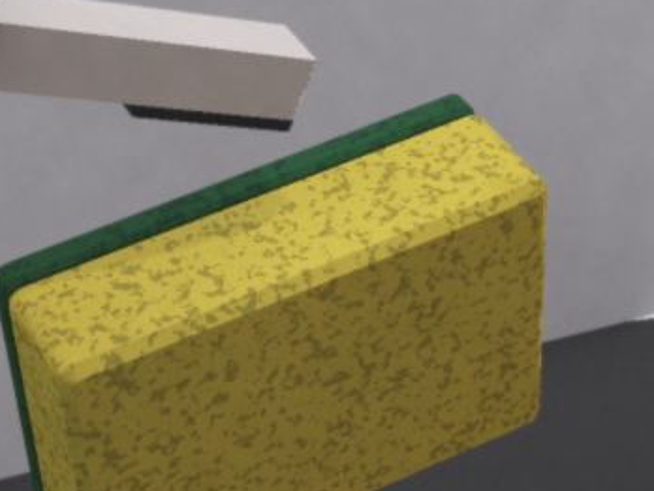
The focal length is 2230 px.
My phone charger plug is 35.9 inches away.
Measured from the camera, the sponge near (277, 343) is 14.5 inches away.
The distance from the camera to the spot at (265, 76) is 13.6 inches.
